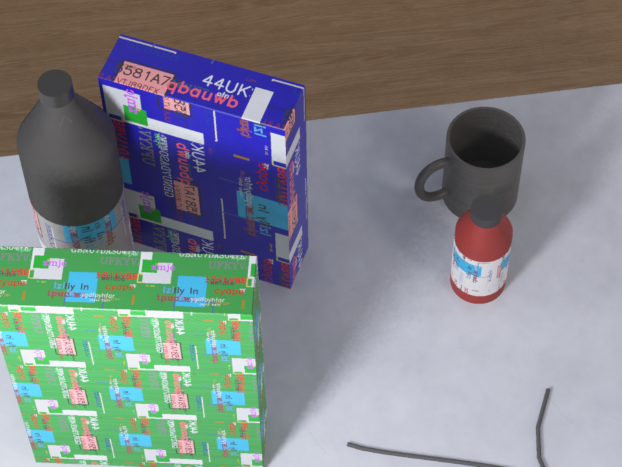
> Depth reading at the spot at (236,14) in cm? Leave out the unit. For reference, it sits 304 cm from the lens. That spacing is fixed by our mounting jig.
304
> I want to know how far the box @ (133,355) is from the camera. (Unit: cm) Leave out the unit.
151
